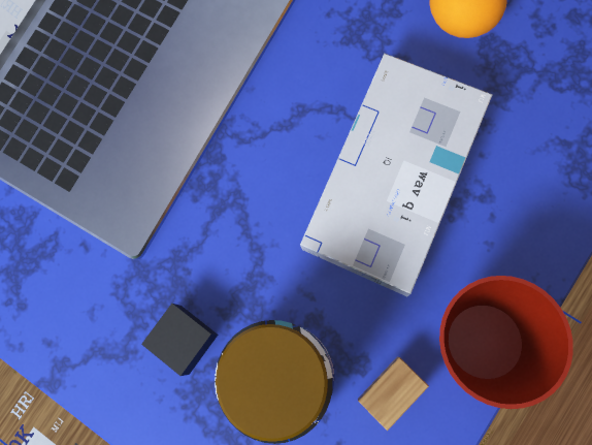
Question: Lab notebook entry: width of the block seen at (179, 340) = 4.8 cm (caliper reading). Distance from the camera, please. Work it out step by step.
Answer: True size = 4.8 cm (from the question)
Endpoints: (157, 322), (201, 356)
Size in the image = sqrt((201 - 157)^2 + (356 - 322)^2) = 56 px
Focal length: about 840 px
Distance from the camera = focal length * true size / size in the image = 840 * 4.8 / 56 = 72.0 cm
